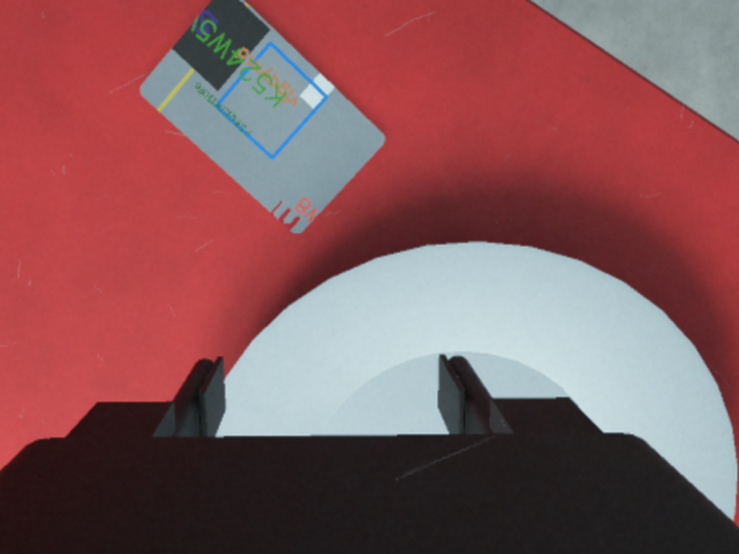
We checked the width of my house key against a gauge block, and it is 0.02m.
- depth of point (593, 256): 0.23m.
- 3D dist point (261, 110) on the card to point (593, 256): 0.15m.
